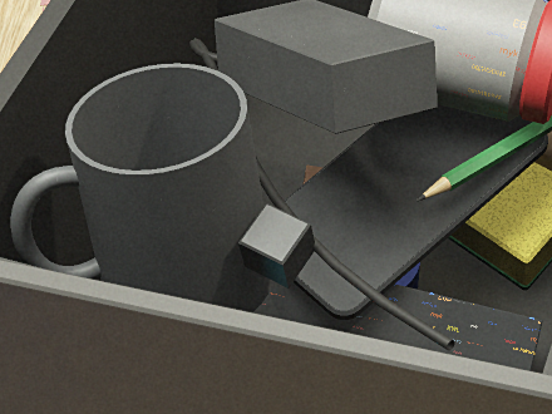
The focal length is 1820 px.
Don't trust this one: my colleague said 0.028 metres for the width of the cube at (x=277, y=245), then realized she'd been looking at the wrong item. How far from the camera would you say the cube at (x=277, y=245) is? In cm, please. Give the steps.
True size ~ 3.3 cm
Endpoints: (247, 230), (308, 260)
Apparent size = sqrt((308 - 247)**2 + (260 - 230)**2) = 68 px
Depth = focal length * true size / apparent size = 1820 * 3.3 / 68 = 88.3 cm
